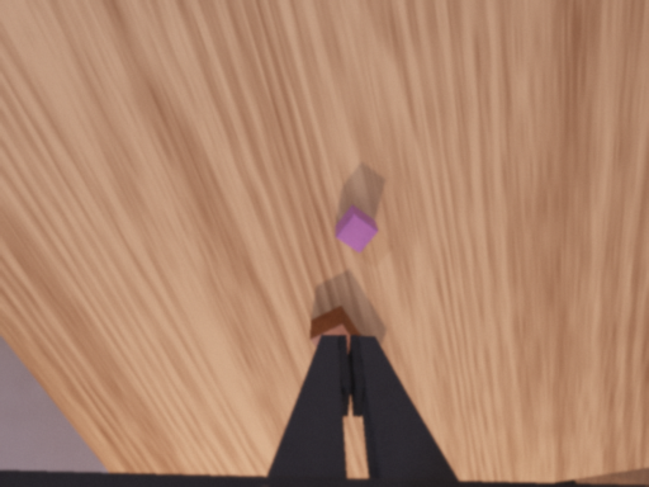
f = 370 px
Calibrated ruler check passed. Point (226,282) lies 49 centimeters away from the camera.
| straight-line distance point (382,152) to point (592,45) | 23 centimeters. |
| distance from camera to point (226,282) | 49 centimeters. |
